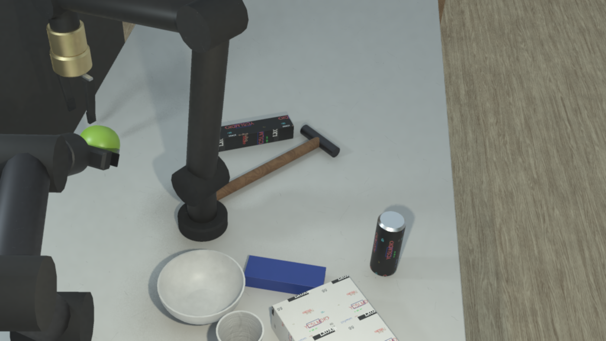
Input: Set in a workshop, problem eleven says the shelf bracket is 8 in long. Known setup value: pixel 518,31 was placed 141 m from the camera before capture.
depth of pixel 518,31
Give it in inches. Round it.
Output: That 141 m doesn't fit this picture. I'd estimate 141 in.
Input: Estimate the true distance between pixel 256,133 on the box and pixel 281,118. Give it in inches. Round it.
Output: 3 in.
